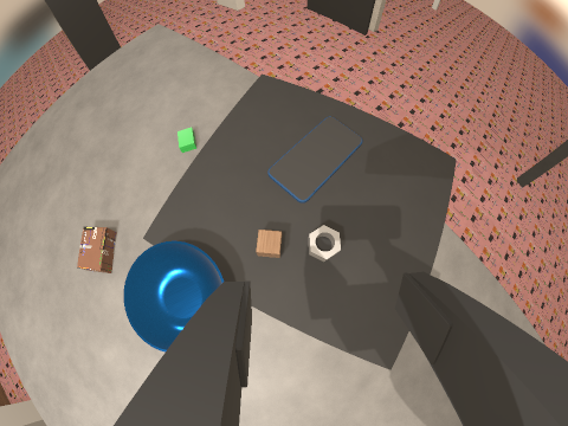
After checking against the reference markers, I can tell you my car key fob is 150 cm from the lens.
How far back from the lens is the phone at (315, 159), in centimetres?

37.7

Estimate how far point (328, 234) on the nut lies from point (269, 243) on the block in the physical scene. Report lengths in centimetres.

7.8

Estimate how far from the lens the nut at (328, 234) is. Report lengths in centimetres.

33.4

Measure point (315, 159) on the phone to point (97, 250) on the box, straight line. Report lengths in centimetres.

34.7

